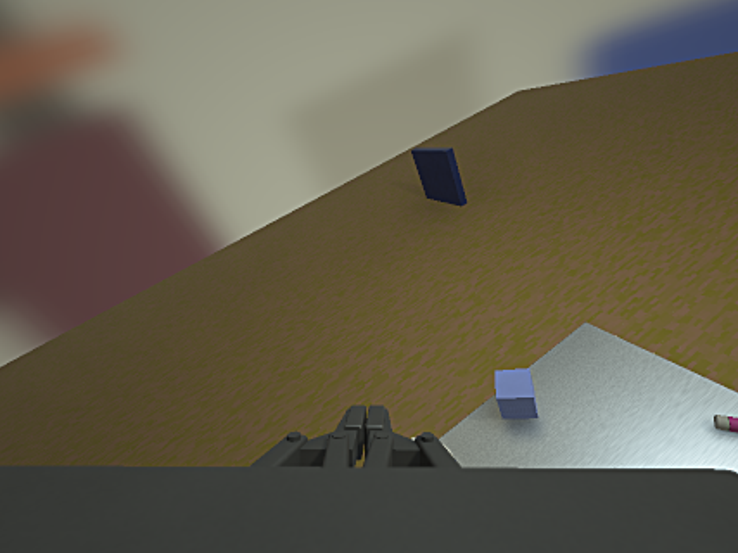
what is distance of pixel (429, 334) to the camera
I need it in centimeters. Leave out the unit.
157.7
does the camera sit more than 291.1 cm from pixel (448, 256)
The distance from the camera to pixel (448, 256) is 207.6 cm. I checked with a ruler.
nope
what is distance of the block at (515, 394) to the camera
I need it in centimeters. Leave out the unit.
43
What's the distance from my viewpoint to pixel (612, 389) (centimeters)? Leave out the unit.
42.8
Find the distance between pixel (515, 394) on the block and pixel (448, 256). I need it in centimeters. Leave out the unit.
169.7
